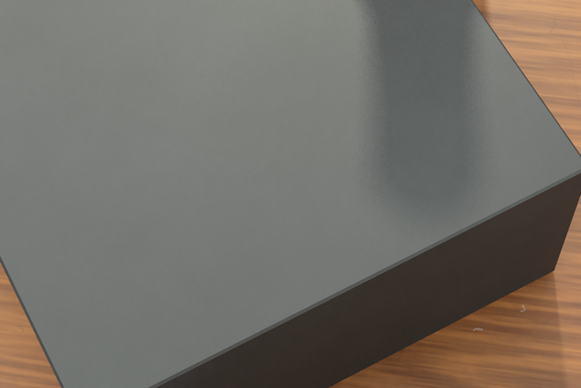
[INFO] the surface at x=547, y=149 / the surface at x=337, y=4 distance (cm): 8.3
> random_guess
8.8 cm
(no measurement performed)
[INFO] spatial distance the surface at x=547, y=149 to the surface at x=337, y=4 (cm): 8.3
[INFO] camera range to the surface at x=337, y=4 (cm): 47.8
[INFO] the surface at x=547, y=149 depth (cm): 45.4
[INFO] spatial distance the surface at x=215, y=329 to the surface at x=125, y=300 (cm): 2.8
